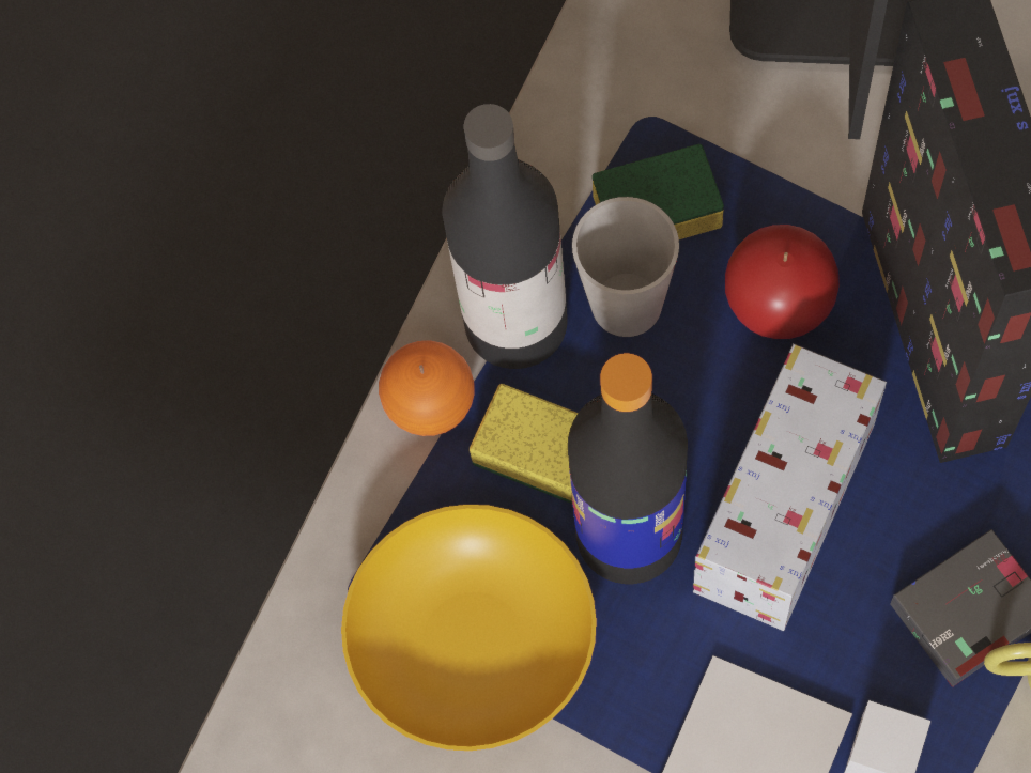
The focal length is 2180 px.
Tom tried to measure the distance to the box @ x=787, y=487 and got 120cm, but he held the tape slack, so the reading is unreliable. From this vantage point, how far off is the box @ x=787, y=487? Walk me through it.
Real span: about 7.2 cm
Opposite edges: (738, 464), (836, 507)
Apparent span = sqrt((836 - 738)^2 + (507 - 464)^2) = 107 px
Depth = focal length * real span / apparent span = 2180 * 7.2 / 107 = 146.7 cm
